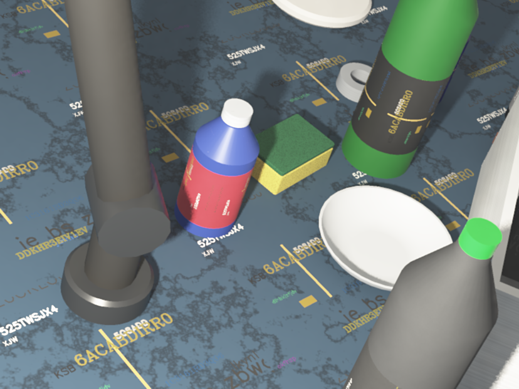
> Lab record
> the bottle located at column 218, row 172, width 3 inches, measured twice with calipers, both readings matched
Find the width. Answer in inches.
3
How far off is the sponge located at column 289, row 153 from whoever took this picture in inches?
61
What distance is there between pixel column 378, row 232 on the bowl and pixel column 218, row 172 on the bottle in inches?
11
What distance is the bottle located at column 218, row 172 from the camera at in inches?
54
